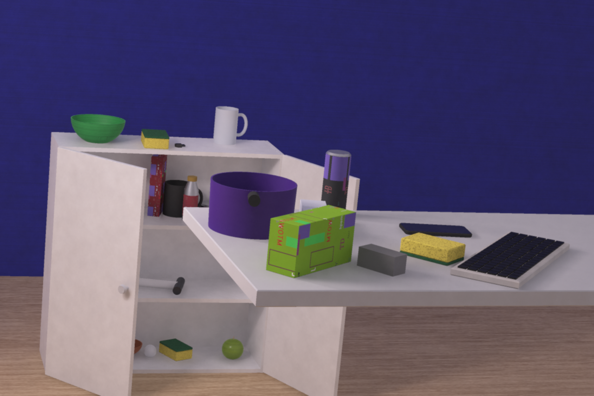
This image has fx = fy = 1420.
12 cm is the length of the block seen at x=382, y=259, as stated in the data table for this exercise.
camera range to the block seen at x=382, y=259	340 cm
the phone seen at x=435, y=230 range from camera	384 cm
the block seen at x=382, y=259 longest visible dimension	12 cm
